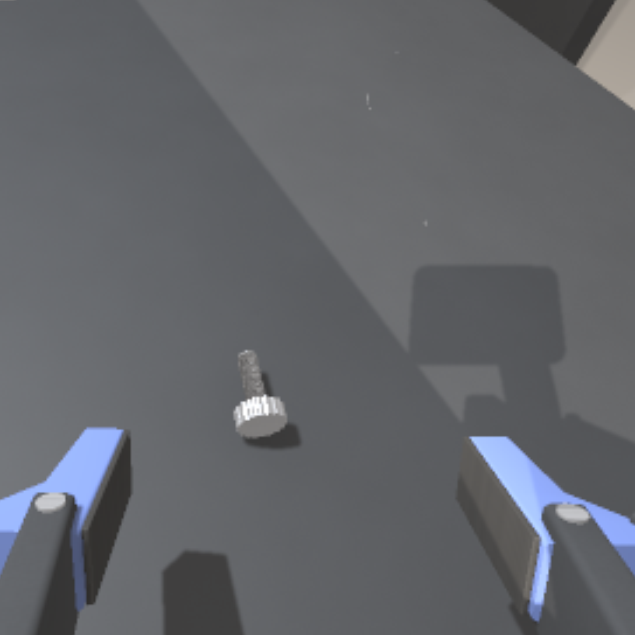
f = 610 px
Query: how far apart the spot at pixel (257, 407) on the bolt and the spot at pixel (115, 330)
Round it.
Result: Roughly 6 centimeters.
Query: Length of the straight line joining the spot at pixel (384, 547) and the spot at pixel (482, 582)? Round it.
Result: Roughly 3 centimeters.
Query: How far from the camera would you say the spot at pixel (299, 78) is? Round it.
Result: Roughly 30 centimeters.
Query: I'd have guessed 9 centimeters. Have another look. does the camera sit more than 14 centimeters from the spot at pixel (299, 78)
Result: Yes.
